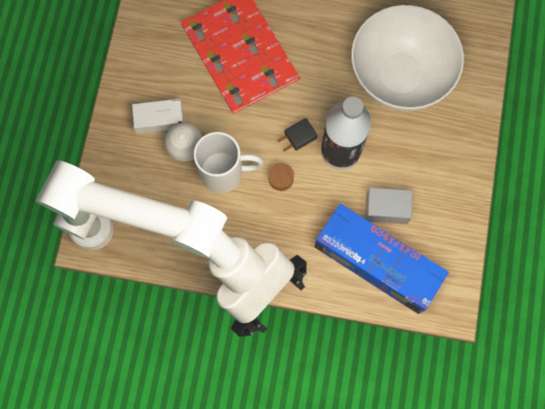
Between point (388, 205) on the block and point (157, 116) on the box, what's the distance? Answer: ~41.6 cm.
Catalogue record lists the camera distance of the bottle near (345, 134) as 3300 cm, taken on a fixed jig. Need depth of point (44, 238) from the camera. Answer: ~206.4 cm.
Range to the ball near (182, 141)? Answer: ~127.9 cm.
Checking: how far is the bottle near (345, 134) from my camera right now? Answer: Roughly 117.7 cm. The 3300 cm figure must have the wrong number or unit.
